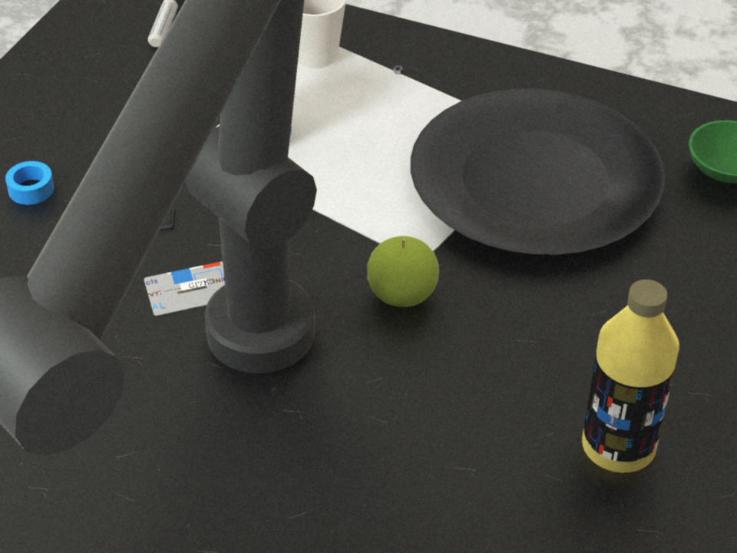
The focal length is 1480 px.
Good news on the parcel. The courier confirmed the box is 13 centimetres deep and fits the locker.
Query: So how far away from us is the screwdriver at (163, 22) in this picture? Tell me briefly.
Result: The camera is 173.7 centimetres from the screwdriver at (163, 22).
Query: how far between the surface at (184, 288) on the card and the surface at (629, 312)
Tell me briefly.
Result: Roughly 46.8 centimetres in a straight line.
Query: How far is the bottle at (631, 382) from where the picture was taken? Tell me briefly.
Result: Maybe 121.2 centimetres.
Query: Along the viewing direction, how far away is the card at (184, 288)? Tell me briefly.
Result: It's 145.3 centimetres away.
